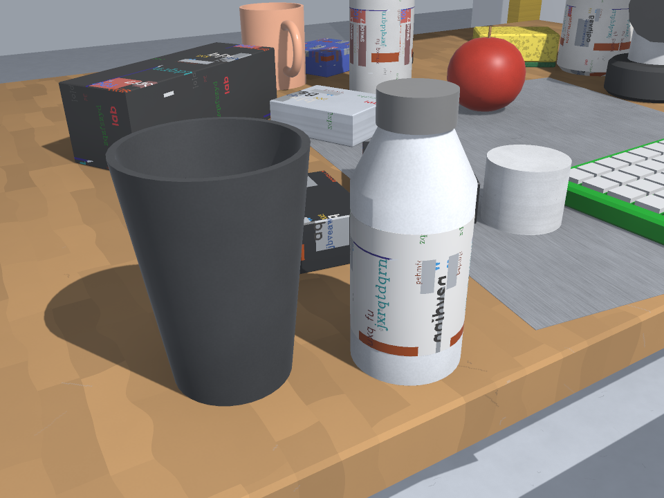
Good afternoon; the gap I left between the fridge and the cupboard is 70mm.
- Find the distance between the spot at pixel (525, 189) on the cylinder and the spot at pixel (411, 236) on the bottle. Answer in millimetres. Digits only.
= 165
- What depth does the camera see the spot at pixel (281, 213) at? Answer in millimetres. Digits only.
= 216
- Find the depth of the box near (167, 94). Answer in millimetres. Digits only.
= 483
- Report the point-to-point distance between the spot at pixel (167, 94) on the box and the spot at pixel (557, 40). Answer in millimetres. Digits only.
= 523
